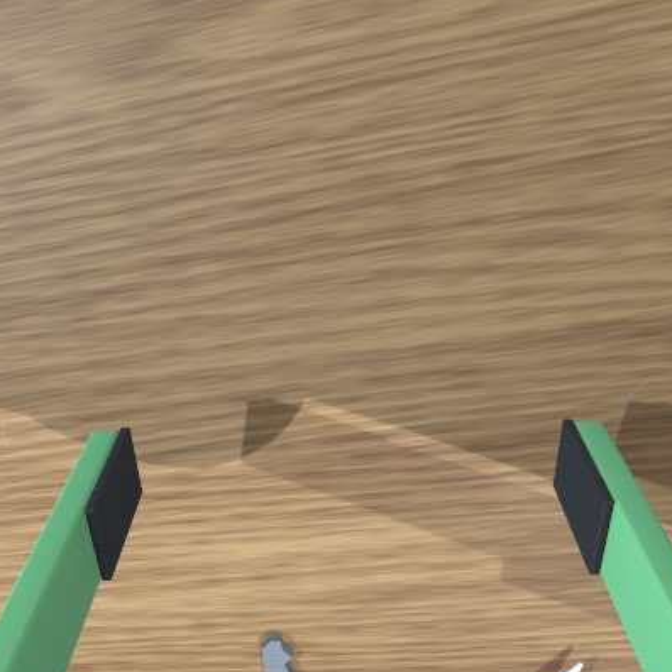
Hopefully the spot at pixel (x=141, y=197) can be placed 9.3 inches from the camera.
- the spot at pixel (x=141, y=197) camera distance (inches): 6.1
